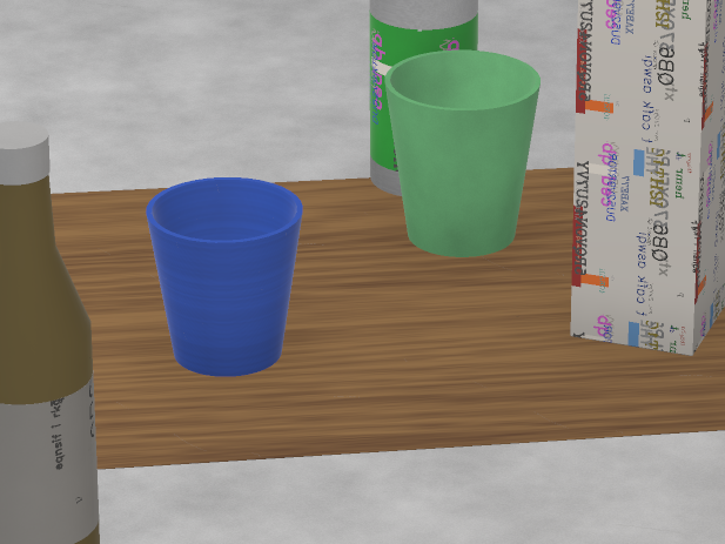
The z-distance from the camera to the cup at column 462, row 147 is 2m.
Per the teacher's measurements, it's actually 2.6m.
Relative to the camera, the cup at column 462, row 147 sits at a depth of 2.6m.
